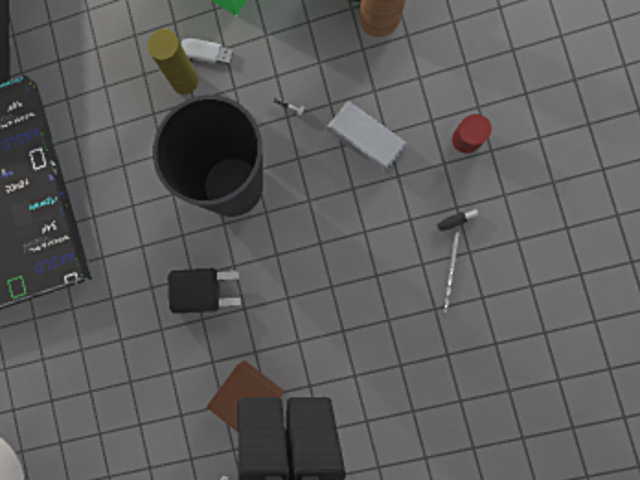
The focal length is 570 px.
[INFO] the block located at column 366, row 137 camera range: 477 mm
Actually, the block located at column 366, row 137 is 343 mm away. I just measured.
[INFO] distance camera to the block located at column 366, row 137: 343 mm
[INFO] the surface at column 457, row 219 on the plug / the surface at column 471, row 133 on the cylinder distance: 48 mm
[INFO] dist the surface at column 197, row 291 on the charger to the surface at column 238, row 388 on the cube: 63 mm
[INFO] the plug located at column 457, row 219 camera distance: 341 mm
